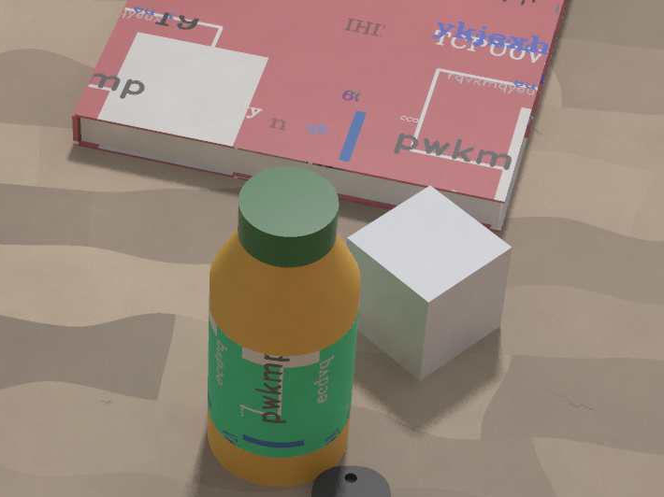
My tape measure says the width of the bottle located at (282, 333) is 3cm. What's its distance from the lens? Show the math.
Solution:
True size = 3.0 cm (your figure)
Endpoints: (208, 323), (356, 329)
Size in the image = sqrt((356 - 208)^2 + (329 - 323)^2) = 148 px
Focal length: about 2450 px
Depth = focal length * true size / size in the image = 2450 * 3.0 / 148 = 49.7 cm
